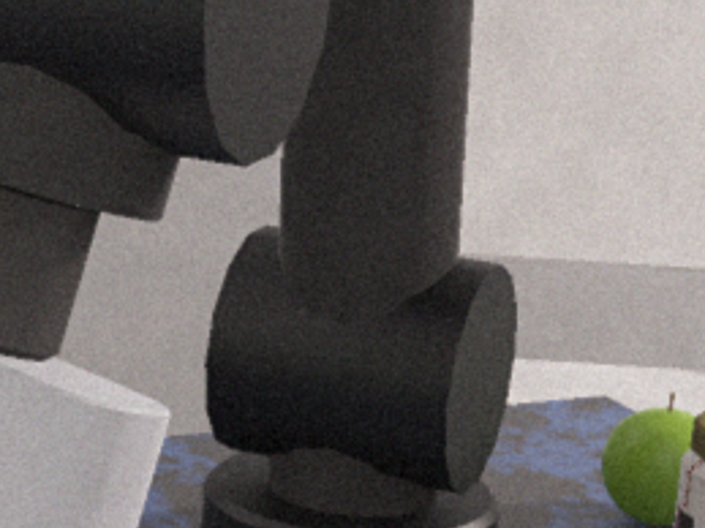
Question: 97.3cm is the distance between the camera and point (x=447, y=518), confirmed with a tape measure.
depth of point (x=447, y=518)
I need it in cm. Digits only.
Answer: 97.3

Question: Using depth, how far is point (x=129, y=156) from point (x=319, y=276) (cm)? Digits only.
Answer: 32.3

